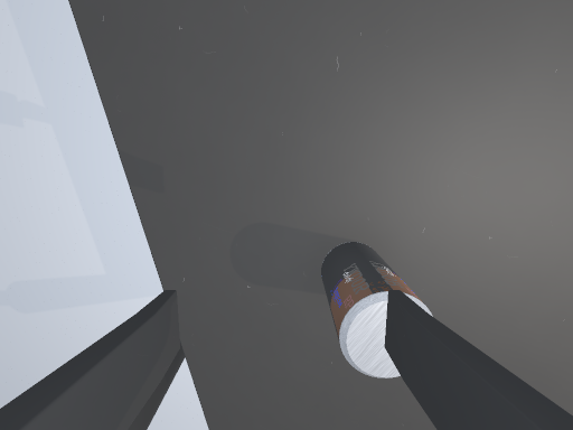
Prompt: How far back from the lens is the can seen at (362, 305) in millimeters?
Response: 186 millimeters from the camera.

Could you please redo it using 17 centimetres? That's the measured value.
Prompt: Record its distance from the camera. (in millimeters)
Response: The stated value is 170 millimeters.

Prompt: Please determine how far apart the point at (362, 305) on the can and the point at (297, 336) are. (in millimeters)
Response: It comes to 151 millimeters.

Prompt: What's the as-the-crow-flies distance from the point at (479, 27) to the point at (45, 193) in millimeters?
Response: 1215 millimeters

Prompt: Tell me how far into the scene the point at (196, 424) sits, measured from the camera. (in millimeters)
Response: Depth: 1129 millimeters.

